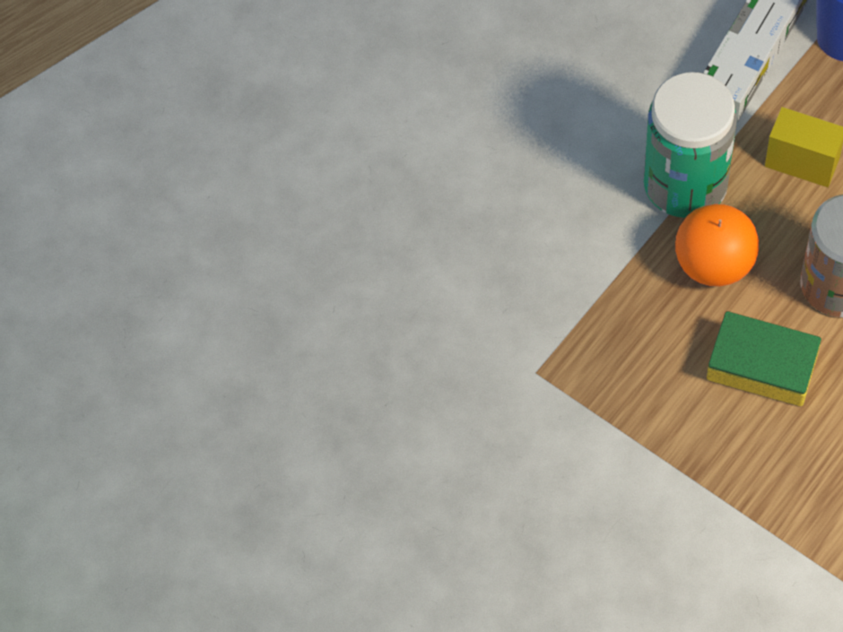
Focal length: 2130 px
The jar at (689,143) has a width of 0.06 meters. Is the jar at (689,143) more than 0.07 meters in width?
No.
